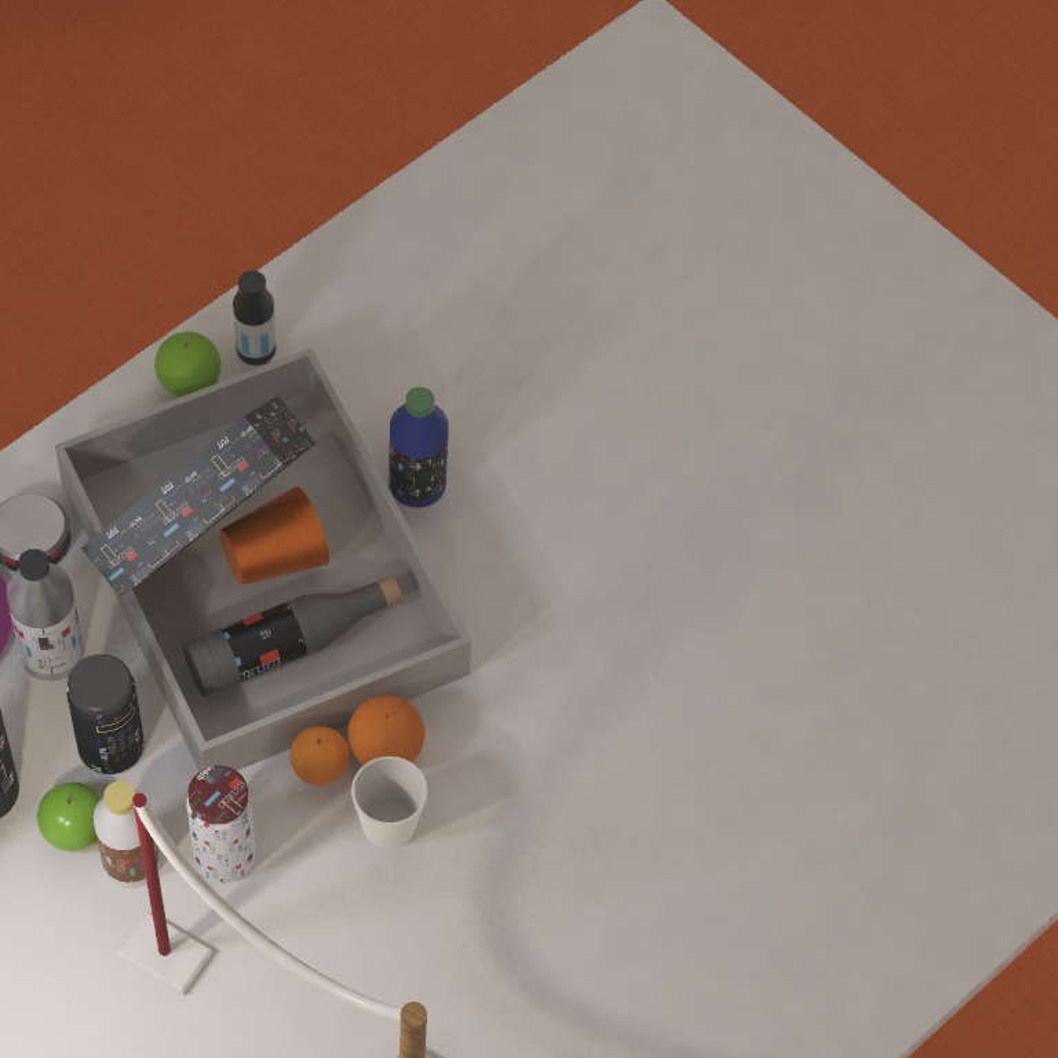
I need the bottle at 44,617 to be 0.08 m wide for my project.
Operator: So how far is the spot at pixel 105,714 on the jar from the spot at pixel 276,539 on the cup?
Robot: The 3D distance between the spot at pixel 105,714 on the jar and the spot at pixel 276,539 on the cup comes to 0.29 m.
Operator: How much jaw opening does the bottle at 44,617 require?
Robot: The bottle at 44,617 has a width of 0.06 m.
